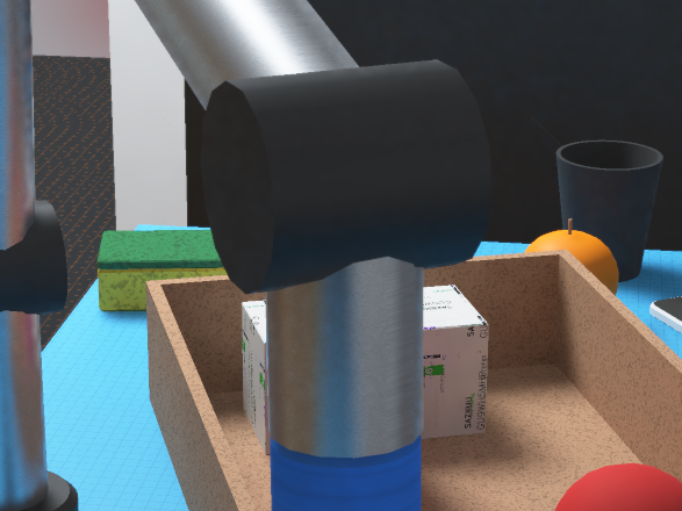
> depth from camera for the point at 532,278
about 1.18 m
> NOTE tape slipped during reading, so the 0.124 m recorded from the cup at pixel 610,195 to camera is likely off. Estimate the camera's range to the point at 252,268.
about 0.484 m
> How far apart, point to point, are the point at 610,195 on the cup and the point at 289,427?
about 0.844 m
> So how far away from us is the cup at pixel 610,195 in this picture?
about 1.319 m
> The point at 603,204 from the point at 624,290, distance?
about 0.062 m
